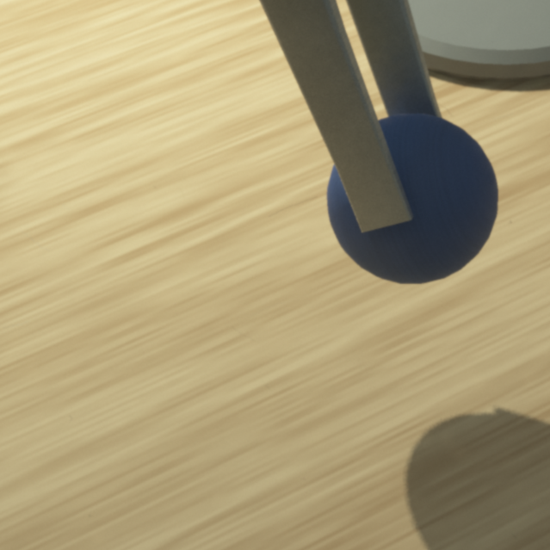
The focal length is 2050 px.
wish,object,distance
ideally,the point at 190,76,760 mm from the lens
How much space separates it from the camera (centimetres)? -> 101.8 cm
